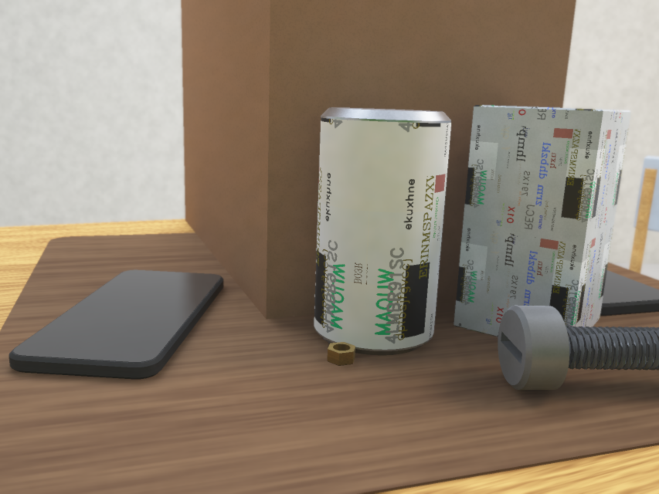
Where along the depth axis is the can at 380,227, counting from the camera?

288 mm

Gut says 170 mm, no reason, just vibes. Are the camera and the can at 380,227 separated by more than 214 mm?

Yes

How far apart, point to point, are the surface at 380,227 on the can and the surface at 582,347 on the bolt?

106 mm

